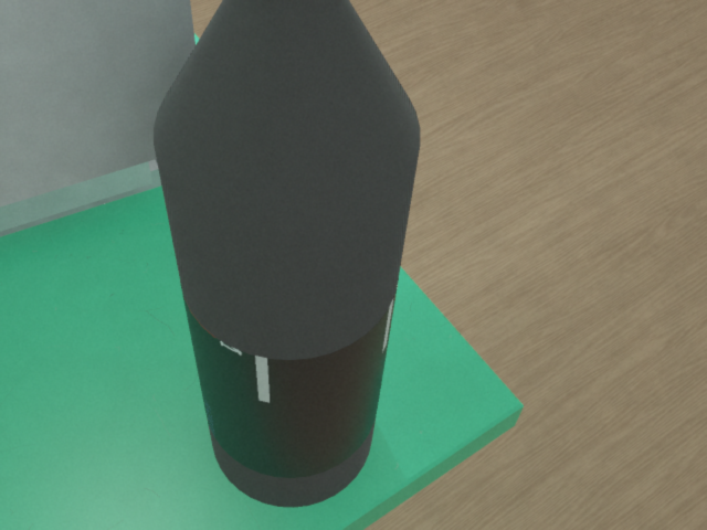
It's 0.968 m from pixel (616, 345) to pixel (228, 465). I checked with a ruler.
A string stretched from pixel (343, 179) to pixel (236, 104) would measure 0.033 m.
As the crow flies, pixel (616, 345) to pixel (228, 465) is 0.968 m.
